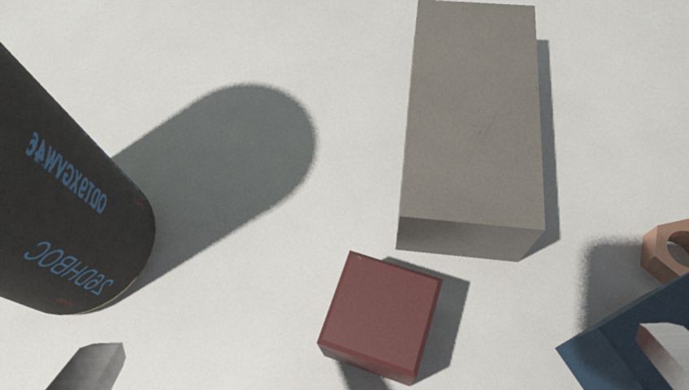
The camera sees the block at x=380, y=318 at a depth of 139 mm.
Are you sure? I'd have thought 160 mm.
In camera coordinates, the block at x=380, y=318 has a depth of 139 mm.
